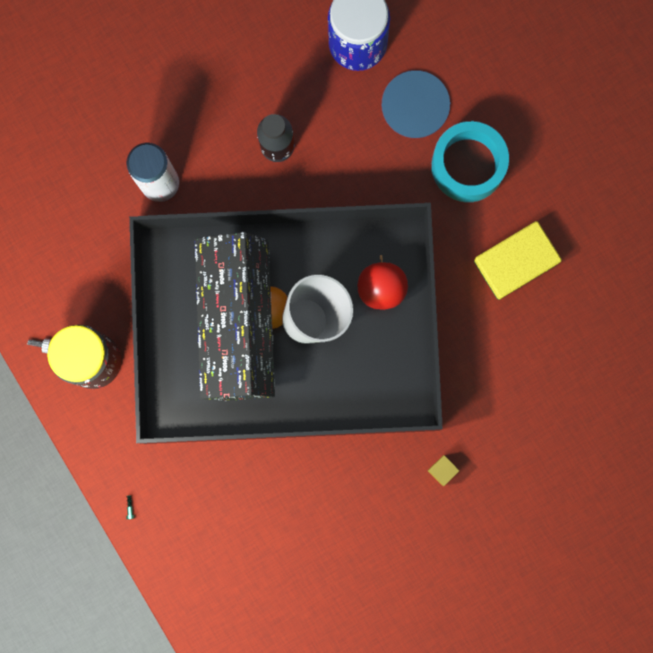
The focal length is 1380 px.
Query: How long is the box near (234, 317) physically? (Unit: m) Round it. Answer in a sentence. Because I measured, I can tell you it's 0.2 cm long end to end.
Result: That 0.2 cm doesn't fit this picture. I'd estimate 0.2 m.
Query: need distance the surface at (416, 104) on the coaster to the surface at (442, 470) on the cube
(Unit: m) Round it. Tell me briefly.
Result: About 0.5 m apart.
